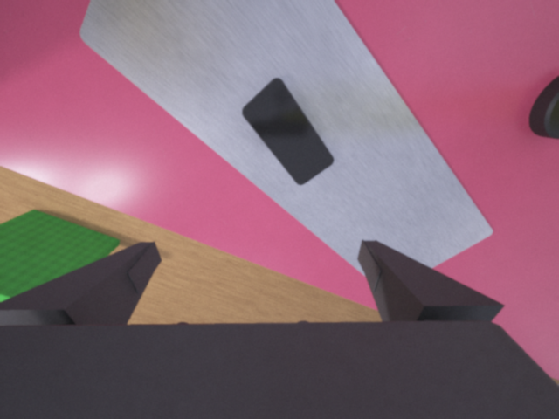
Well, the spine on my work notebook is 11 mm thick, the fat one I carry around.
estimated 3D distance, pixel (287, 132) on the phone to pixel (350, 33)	132 mm.
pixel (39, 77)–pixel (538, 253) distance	883 mm.
